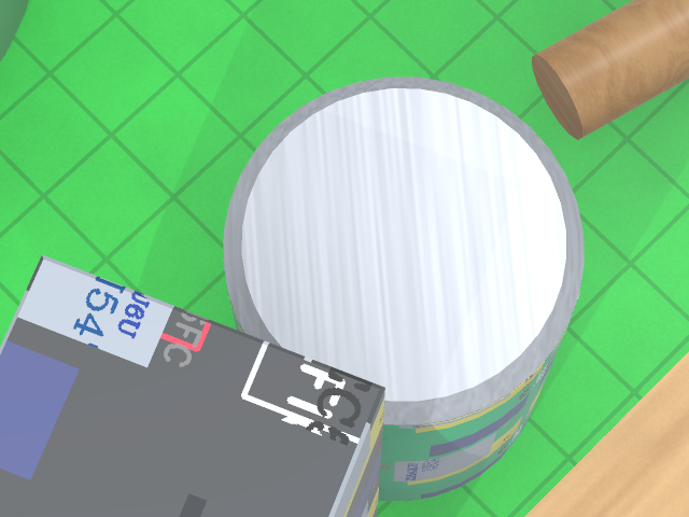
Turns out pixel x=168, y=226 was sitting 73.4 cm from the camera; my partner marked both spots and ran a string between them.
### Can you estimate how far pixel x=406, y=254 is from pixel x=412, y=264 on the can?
0.3 cm

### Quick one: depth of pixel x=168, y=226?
The stated value is 73.4 cm.

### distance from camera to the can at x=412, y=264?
The depth is 57.4 cm.

